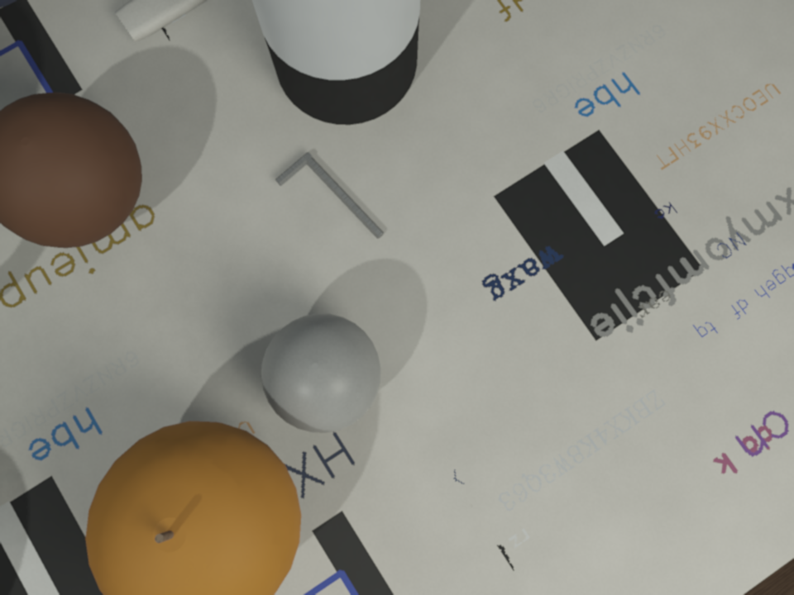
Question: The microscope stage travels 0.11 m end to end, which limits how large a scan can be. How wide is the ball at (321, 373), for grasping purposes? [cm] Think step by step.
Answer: Depth ~ 27.0 cm
Edge pixels: (261, 373), (380, 373)
Apparent size = 380 - 261 = 119 px
Focal length ~ 780 px
True size = depth * apparent size / focal length = 27.0 * 119 / 780 = 4.1 cm
